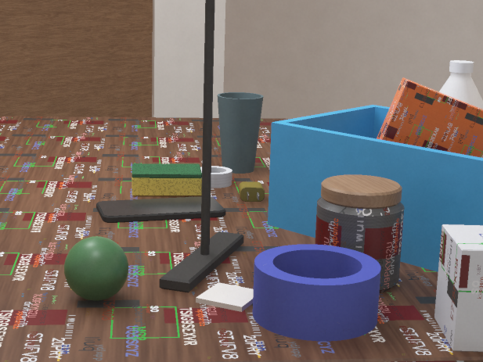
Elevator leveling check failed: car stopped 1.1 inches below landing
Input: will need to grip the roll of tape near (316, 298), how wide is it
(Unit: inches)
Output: Around 4.1 inches
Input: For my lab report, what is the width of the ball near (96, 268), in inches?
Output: Around 2.2 inches
